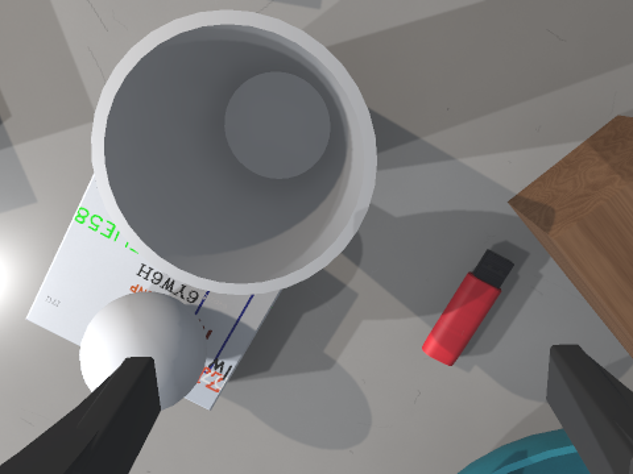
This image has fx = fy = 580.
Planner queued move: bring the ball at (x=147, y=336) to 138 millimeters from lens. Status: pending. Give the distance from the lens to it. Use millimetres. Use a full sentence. The ball at (x=147, y=336) is at a depth of 192 millimeters.
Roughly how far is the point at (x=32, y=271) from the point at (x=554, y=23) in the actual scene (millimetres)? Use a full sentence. In the real scene, the point at (x=32, y=271) and the point at (x=554, y=23) are separated by 233 millimeters, point to point.
